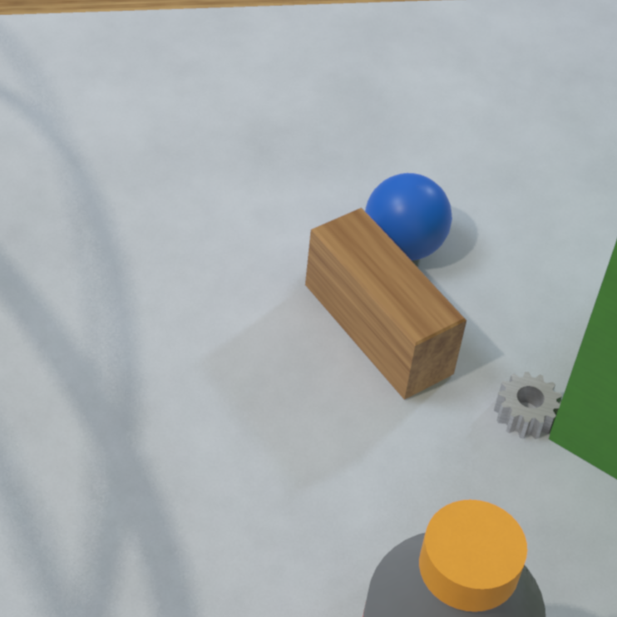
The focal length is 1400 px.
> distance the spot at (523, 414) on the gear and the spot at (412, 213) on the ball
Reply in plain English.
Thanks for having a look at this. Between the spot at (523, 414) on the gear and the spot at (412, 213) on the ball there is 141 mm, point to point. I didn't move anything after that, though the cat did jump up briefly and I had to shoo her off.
Based on your figure, 141 mm.
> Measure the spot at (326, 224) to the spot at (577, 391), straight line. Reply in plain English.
I get 177 mm.
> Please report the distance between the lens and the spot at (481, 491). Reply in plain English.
The camera is 767 mm from the spot at (481, 491).
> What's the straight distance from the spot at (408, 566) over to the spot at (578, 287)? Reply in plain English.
347 mm
